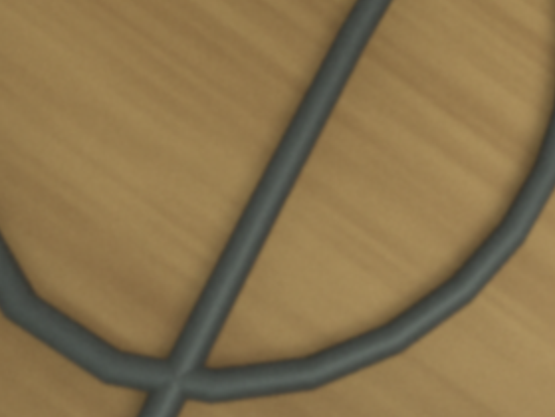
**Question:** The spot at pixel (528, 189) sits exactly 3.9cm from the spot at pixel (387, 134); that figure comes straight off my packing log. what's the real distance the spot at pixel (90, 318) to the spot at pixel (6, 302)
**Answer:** 1.7cm

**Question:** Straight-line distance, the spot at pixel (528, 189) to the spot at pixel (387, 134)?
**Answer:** 3.9cm

